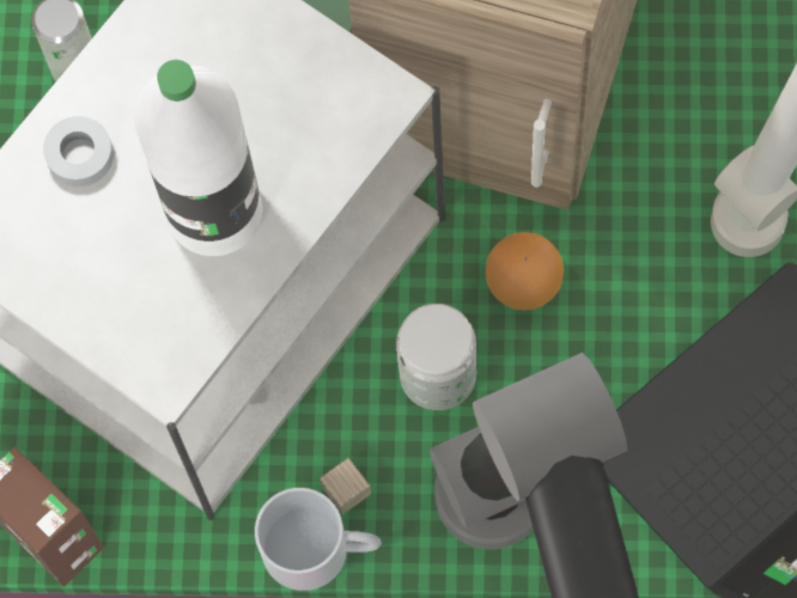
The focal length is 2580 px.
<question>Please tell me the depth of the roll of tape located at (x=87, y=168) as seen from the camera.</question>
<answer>roughly 2.36 m</answer>
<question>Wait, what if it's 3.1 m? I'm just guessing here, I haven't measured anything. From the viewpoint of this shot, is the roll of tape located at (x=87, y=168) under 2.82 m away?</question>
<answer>yes</answer>
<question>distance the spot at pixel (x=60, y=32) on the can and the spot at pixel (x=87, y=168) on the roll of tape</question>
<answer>roughly 0.34 m</answer>
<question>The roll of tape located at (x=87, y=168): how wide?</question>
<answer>roughly 0.06 m</answer>
